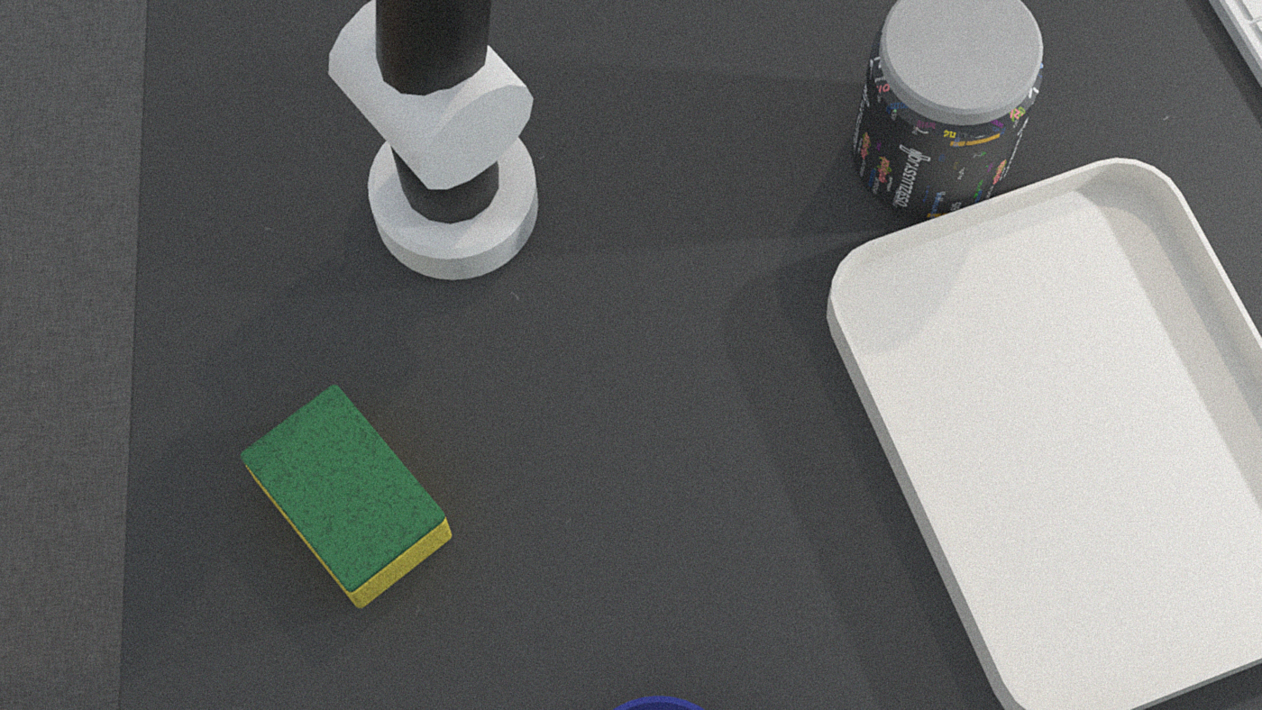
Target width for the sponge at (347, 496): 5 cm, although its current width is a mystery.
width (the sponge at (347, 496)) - 6 cm
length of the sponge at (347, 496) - 10 cm
